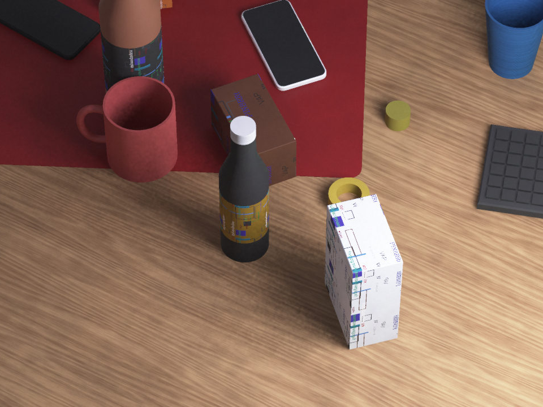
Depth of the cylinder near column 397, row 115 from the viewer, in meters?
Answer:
About 3.1 m
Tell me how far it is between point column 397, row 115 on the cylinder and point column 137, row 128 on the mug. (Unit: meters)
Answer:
About 0.3 m
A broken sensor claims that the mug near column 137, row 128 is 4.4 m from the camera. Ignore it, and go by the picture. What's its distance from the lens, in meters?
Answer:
About 3.1 m
